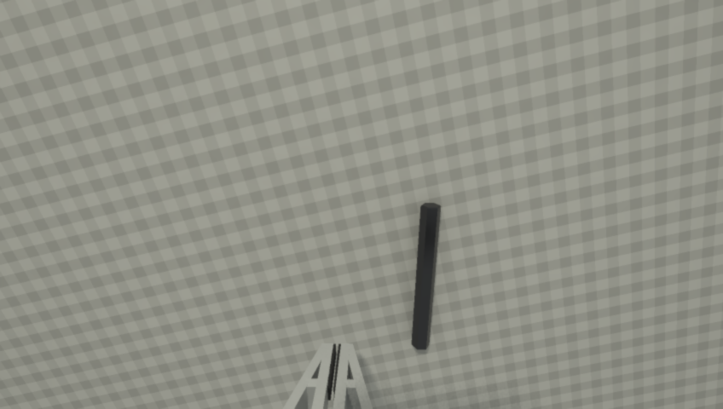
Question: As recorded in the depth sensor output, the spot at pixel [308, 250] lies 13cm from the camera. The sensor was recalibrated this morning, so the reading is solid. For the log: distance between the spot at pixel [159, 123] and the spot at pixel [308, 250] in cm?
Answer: It comes to 6.4 cm.

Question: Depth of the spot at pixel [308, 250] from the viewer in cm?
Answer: From what you told me, 13 cm.

